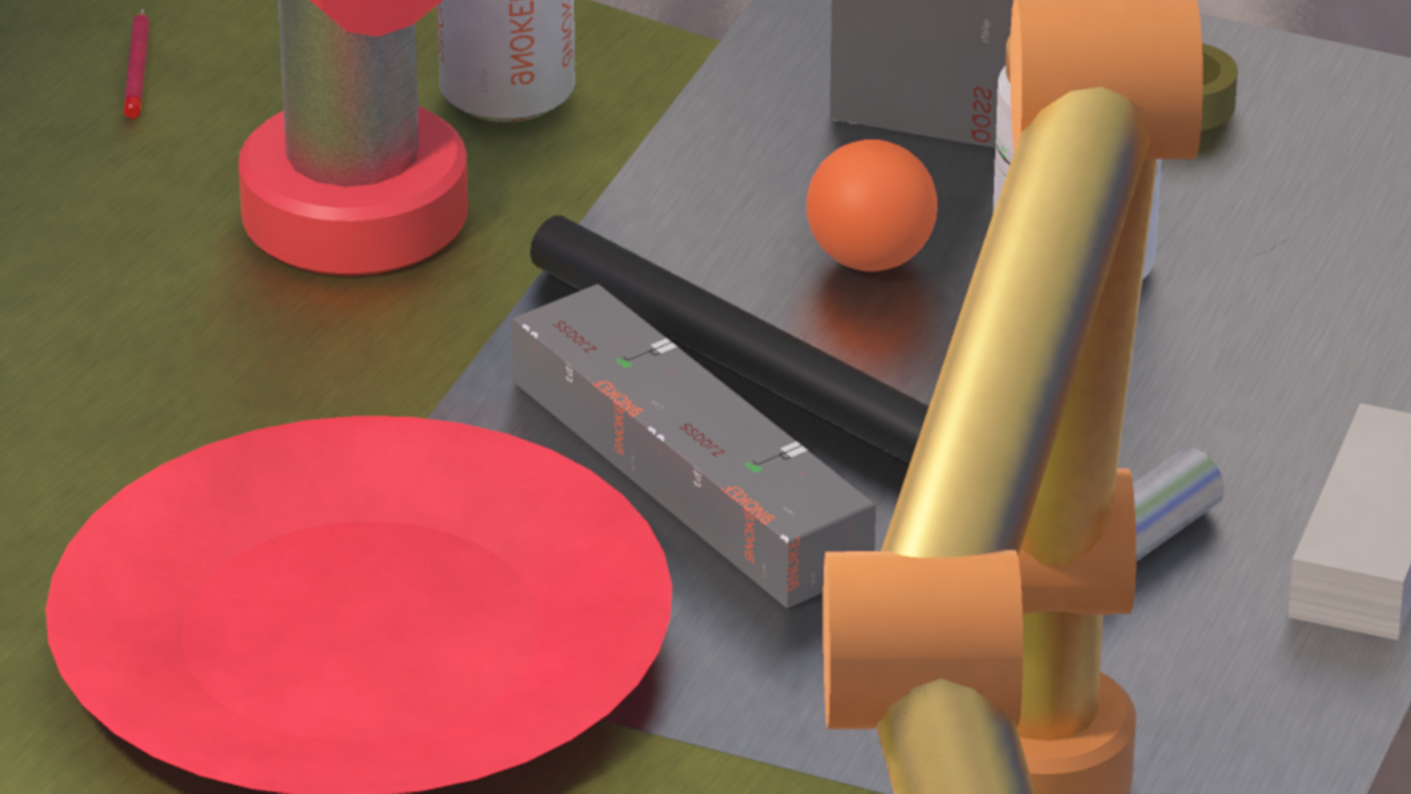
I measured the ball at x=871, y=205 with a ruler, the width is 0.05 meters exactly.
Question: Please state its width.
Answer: 0.05 meters.

